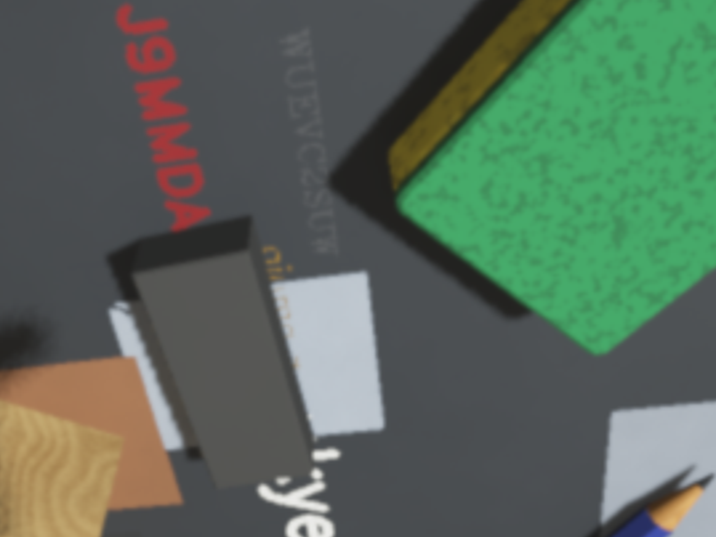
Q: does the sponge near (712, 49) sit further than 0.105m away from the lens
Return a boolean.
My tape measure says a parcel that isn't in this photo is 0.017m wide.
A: True
